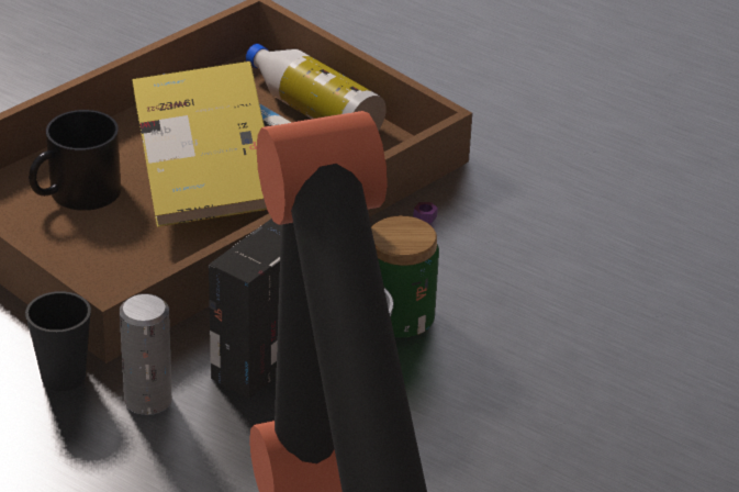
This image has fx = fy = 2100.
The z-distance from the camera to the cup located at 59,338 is 2.28 meters.
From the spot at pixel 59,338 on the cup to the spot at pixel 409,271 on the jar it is 0.4 meters.
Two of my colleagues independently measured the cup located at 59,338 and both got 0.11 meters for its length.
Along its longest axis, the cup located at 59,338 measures 0.11 meters.
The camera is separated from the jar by 2.41 meters.
